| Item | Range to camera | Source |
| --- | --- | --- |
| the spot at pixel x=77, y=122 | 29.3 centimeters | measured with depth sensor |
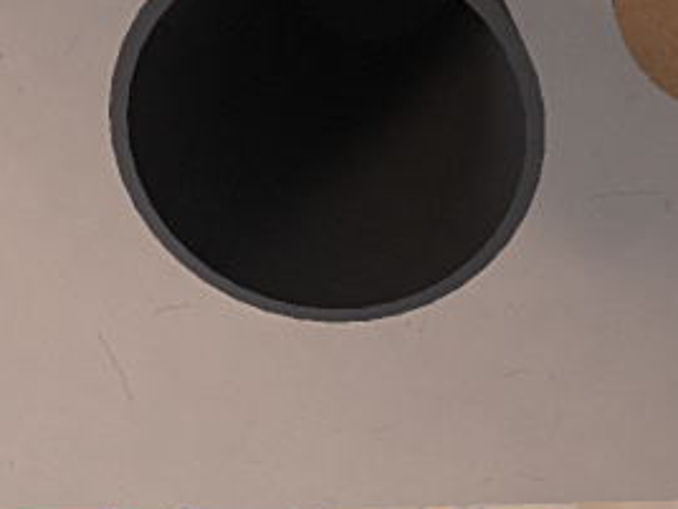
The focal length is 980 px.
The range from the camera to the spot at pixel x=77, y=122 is 29.3 centimeters.
